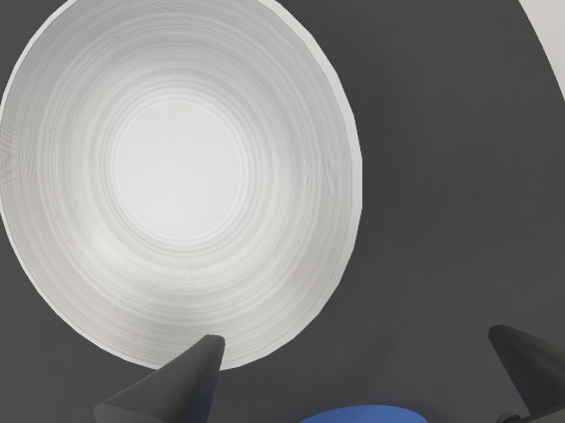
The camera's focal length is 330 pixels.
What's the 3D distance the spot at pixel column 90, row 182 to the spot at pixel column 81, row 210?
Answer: Approx. 1.5 centimetres
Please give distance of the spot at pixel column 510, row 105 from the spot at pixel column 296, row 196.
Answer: Approx. 11.1 centimetres
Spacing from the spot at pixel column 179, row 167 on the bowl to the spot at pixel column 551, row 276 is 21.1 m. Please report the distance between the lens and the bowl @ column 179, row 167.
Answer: Approx. 14 centimetres
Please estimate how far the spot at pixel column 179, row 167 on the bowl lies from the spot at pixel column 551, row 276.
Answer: That 21.1 m doesn't fit this picture. I'd estimate 21.1 centimetres.
